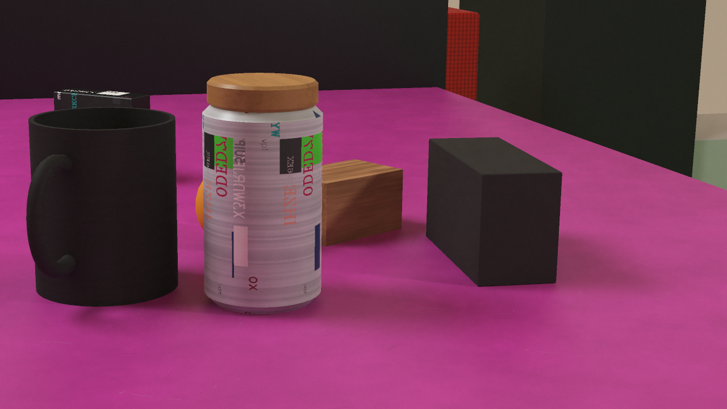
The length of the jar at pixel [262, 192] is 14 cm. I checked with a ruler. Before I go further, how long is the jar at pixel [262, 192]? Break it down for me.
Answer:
Physical size = 14.0 cm (your figure)
No estimate is needed, so the answer is 14.0 cm.
